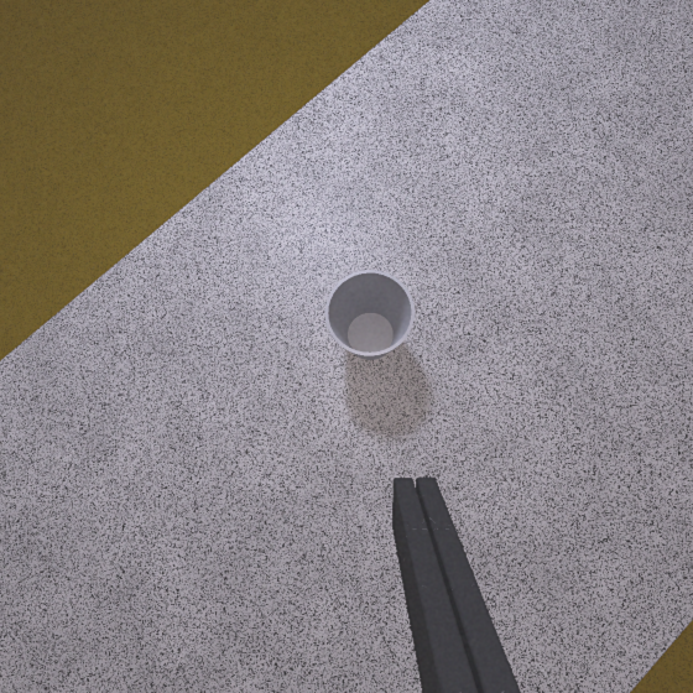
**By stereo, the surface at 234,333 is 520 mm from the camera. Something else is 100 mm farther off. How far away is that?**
620 mm

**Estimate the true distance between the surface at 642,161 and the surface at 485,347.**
348 mm

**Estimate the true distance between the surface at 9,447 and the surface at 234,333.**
331 mm

